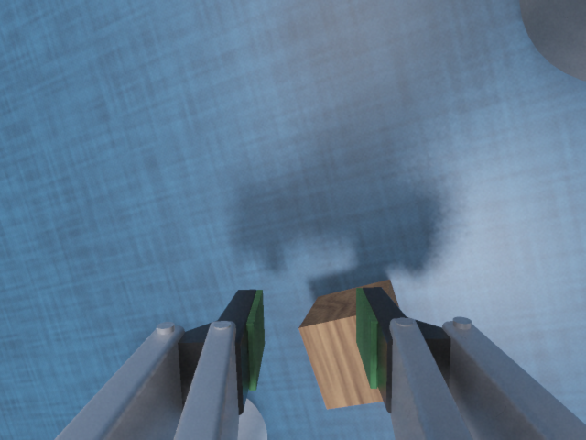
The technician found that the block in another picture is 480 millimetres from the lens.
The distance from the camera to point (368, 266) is 176 millimetres.
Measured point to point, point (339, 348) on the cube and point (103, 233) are 144 millimetres apart.
